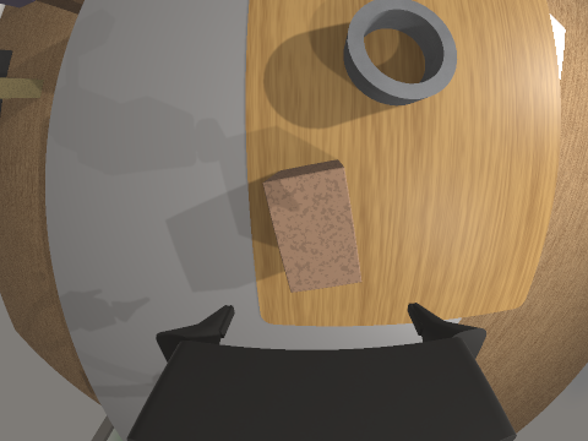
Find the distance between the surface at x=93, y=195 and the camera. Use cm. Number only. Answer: 30.8
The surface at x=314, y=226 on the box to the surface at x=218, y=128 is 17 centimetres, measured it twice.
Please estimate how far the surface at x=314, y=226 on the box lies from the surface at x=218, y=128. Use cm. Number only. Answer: 17
